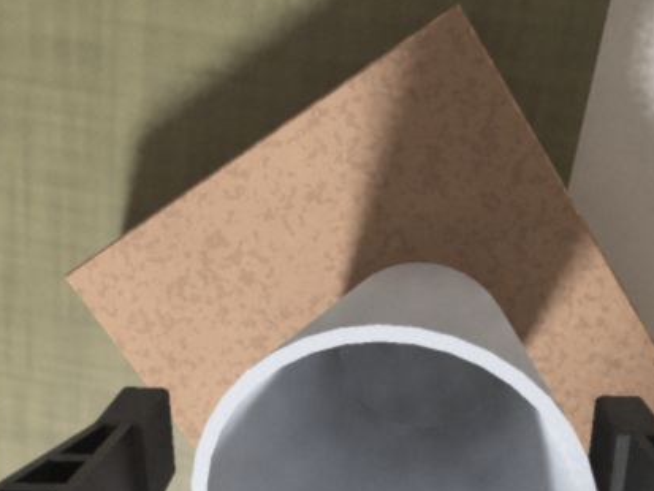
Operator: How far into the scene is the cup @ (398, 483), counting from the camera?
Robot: 19.3 cm.
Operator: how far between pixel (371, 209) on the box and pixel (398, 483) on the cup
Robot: 7.7 cm.
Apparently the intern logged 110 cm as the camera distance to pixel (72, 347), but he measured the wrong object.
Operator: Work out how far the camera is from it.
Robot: 28.1 cm.
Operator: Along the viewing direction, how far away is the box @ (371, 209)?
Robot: 20.8 cm.
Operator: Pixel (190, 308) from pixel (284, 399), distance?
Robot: 6.3 cm.
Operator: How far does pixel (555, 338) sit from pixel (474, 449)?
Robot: 4.1 cm.
